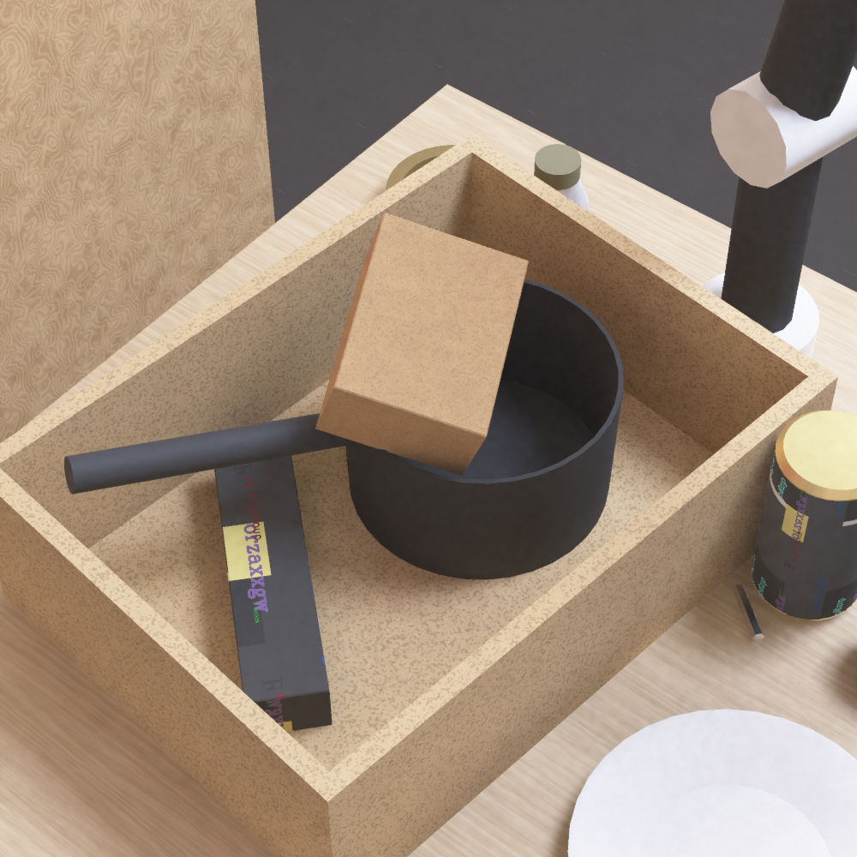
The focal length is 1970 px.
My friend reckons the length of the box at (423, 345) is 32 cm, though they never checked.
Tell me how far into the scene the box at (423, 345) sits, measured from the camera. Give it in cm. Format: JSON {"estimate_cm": 111}
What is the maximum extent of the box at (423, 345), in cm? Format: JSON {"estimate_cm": 13.1}
